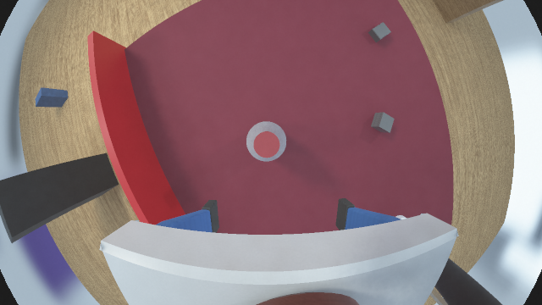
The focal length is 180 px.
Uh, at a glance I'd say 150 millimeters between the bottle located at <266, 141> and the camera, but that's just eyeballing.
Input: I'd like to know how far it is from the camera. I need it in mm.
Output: 208 mm
